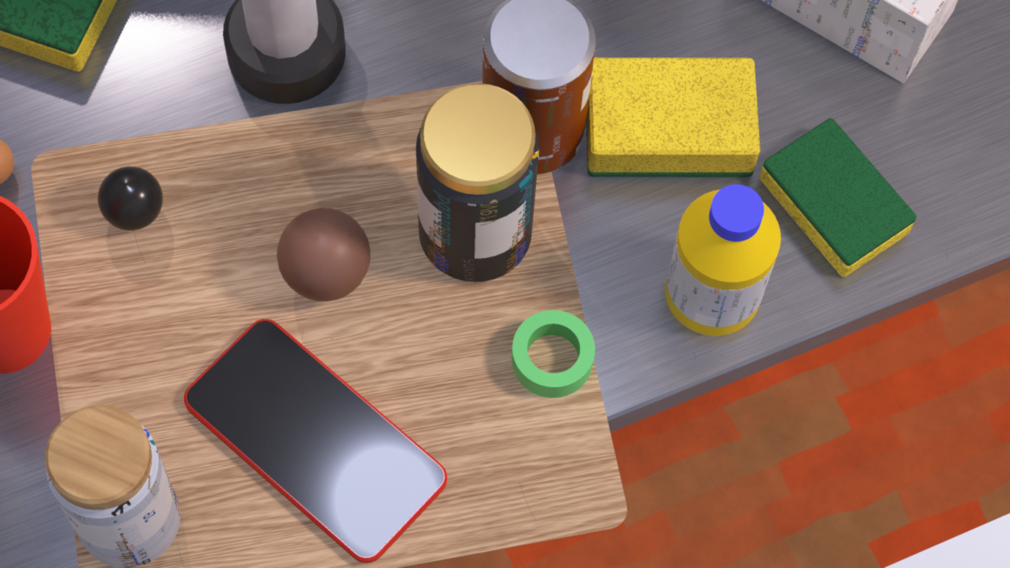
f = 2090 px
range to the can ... 47.9 inches
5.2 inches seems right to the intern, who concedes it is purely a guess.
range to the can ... 47.9 inches
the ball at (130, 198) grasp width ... 1.5 inches
